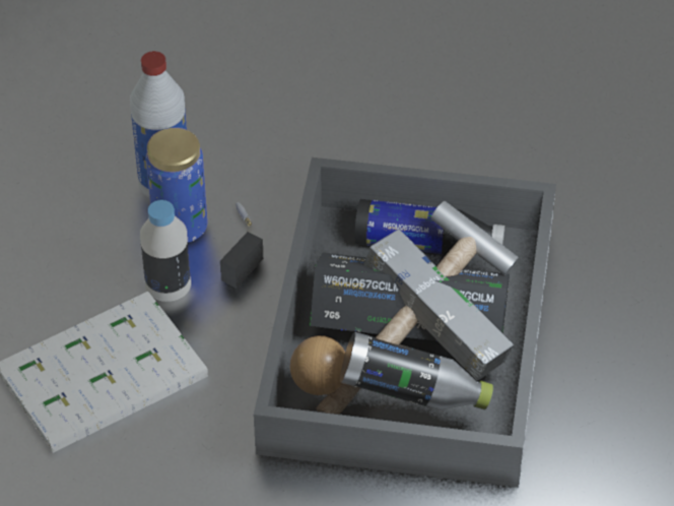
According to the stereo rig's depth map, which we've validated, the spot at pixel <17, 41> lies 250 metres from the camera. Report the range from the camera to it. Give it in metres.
250 metres can't be right. It looks like about 2.94 metres.
